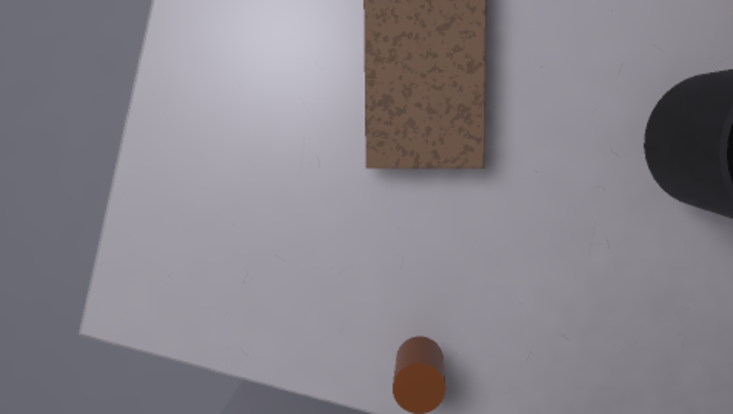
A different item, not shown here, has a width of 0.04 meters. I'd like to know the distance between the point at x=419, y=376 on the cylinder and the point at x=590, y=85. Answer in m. 0.18 meters
